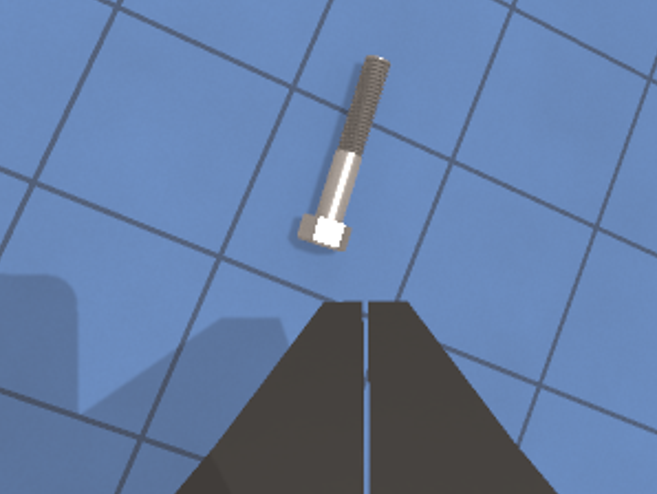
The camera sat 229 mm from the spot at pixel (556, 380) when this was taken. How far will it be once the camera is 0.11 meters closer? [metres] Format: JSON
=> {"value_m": 0.119}
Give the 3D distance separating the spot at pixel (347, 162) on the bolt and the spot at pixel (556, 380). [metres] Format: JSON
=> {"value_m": 0.098}
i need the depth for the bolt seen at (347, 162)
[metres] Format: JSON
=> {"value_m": 0.204}
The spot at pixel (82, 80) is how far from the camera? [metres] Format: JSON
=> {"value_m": 0.2}
